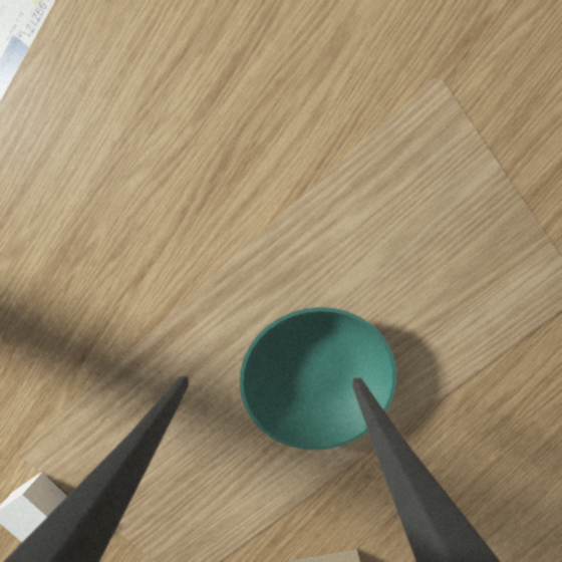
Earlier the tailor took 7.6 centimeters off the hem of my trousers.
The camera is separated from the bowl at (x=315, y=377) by 24 centimeters.
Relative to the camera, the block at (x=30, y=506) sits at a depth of 24 centimeters.
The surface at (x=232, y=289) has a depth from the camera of 23 centimeters.
